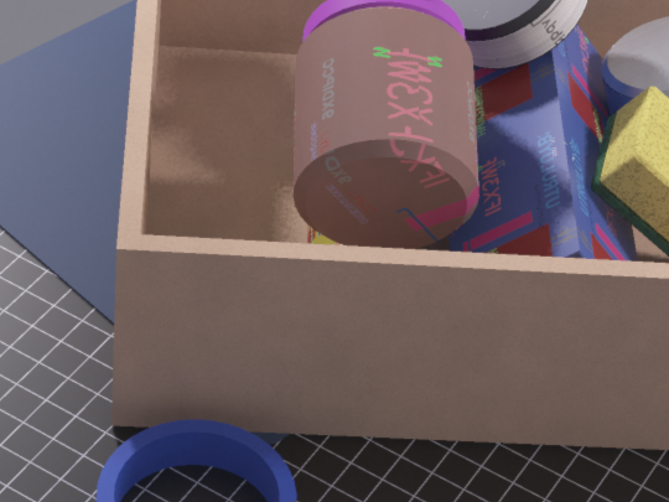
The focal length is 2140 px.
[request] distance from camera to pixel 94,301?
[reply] 110.6 centimetres
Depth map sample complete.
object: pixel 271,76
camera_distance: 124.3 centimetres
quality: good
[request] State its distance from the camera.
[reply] 124.3 centimetres
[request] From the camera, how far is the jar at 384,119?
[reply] 100.5 centimetres
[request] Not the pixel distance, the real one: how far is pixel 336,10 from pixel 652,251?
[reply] 23.6 centimetres
